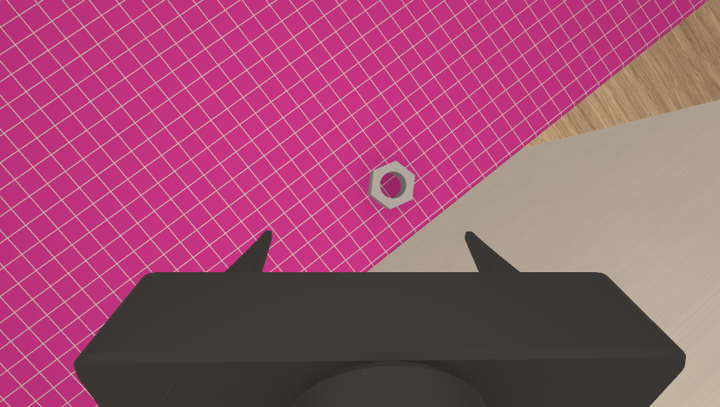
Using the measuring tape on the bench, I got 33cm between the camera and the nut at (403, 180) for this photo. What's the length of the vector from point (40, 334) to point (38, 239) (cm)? 9.4
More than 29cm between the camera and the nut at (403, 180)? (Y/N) Y
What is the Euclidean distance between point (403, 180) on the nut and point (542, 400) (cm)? 23.8
